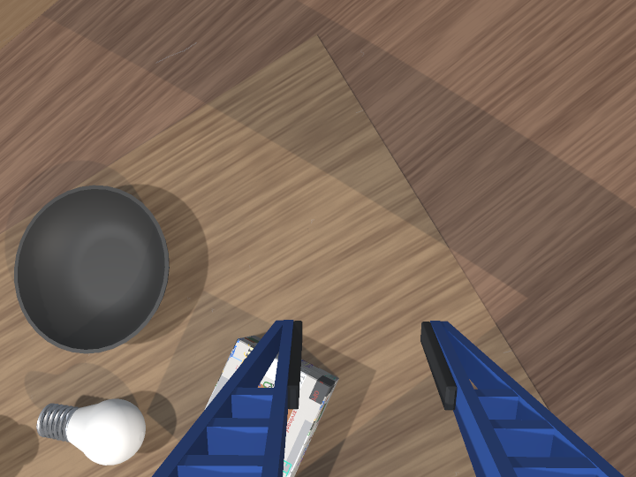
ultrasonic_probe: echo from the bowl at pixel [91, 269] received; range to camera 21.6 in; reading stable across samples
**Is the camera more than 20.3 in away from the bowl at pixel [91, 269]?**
yes

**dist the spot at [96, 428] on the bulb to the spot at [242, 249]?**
around 7.8 in

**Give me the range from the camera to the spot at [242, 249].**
around 20.9 in

